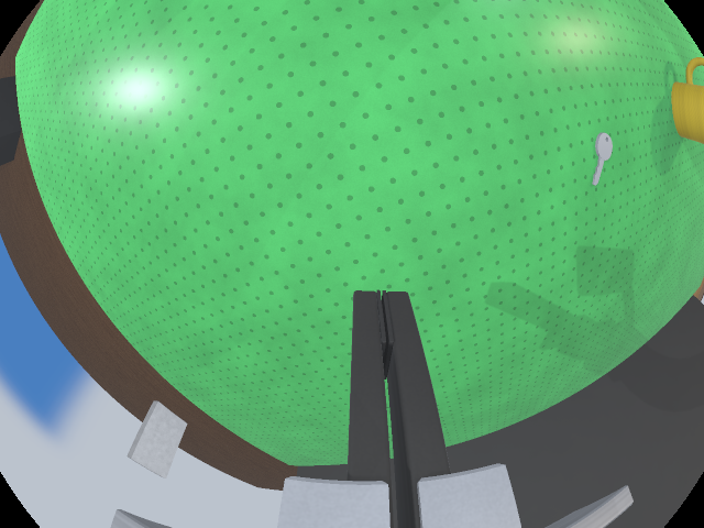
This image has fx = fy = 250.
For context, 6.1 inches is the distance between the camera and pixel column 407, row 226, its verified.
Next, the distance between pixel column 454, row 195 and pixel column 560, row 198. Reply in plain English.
Pixel column 454, row 195 and pixel column 560, row 198 are 3.6 inches apart.
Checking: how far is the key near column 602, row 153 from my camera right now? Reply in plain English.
The camera is separated from the key near column 602, row 153 by 4.5 inches.
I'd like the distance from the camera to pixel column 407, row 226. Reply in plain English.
The distance from the camera to pixel column 407, row 226 is 6.1 inches.
